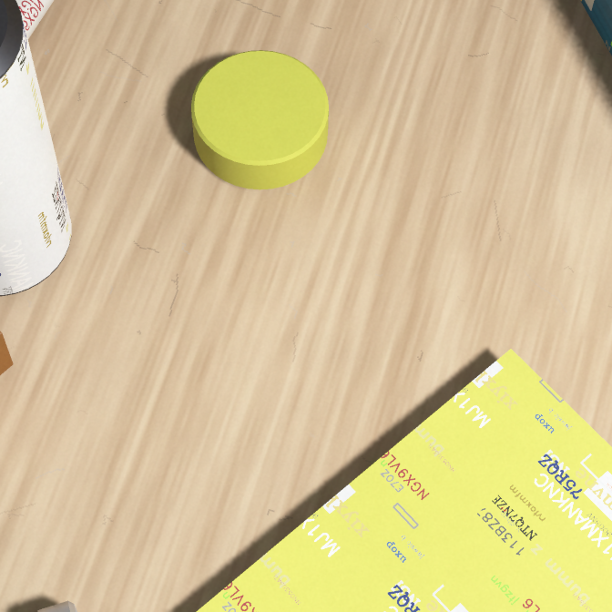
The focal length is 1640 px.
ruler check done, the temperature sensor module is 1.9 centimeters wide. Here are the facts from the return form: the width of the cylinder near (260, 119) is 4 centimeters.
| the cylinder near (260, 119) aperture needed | 4 centimeters |
